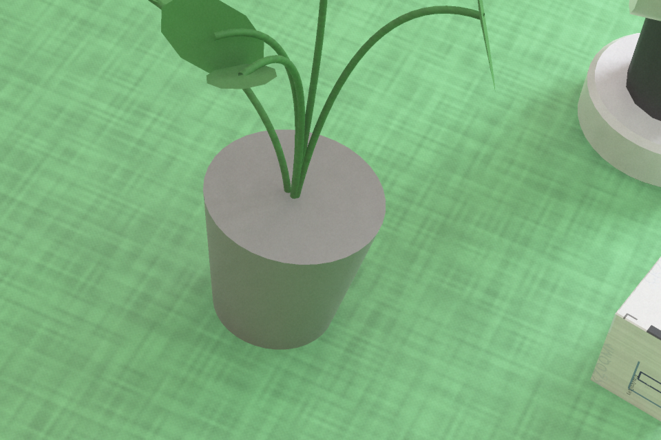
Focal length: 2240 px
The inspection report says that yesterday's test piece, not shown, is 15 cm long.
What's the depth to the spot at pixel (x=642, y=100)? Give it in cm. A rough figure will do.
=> ~141 cm
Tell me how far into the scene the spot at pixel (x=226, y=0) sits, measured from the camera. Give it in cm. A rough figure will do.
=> ~147 cm
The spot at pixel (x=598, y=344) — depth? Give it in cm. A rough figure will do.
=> ~132 cm
